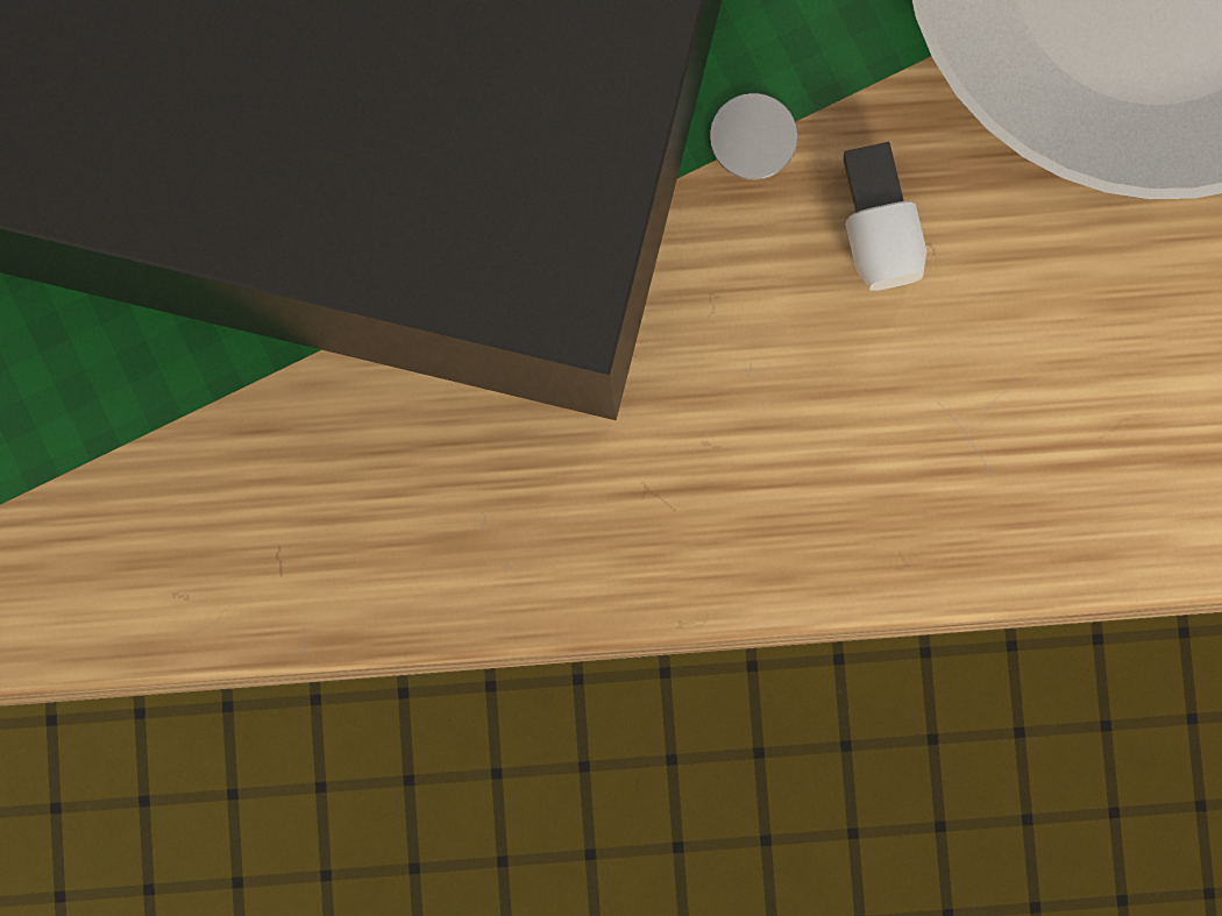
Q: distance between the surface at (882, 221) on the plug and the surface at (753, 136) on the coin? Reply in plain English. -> Roughly 4.8 centimetres.
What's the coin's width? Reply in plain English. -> 2.4 centimetres wide.
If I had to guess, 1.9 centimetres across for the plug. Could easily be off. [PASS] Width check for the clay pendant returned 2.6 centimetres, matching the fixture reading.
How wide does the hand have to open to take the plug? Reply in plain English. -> 2 centimetres
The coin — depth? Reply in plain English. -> Around 98.3 centimetres.
